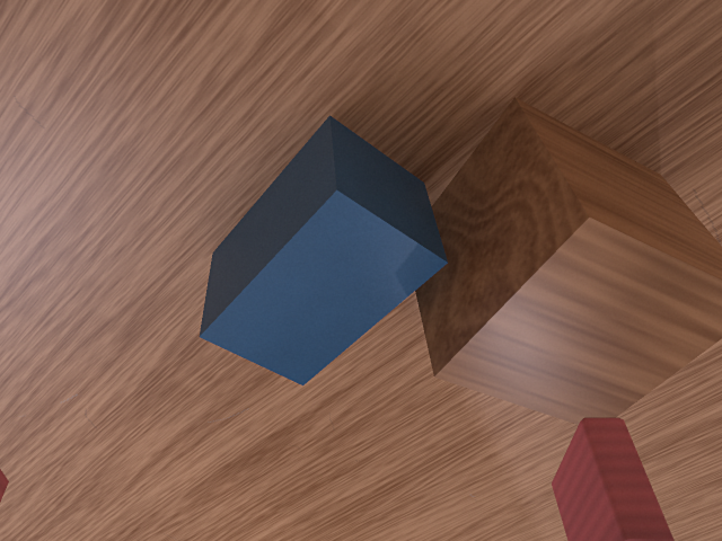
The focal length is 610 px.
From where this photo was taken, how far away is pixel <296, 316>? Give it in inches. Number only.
5.8
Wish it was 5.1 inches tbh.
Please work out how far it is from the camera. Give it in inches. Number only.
5.8
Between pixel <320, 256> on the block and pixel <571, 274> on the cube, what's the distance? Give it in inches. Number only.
2
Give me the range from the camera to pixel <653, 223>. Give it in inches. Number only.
5.2
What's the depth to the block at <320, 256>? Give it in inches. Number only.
5.3
